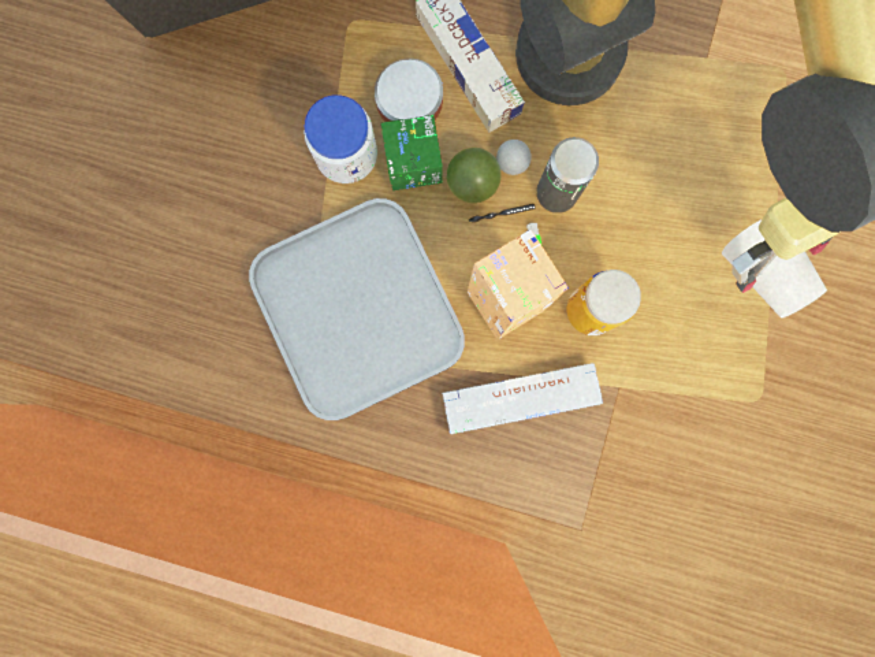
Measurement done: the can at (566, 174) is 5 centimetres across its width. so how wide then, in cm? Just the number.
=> 5
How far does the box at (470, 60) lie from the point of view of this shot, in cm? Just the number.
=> 98
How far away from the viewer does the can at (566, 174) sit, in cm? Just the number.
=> 86
